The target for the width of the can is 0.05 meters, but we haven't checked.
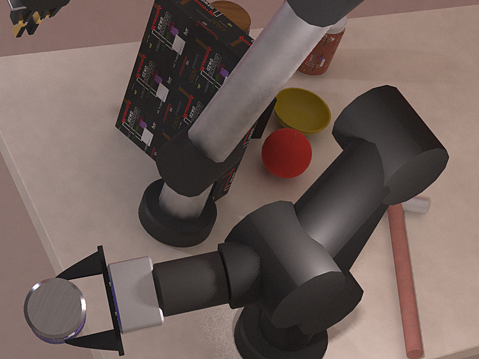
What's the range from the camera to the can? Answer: 1.48 meters
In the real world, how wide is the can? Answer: 0.07 meters
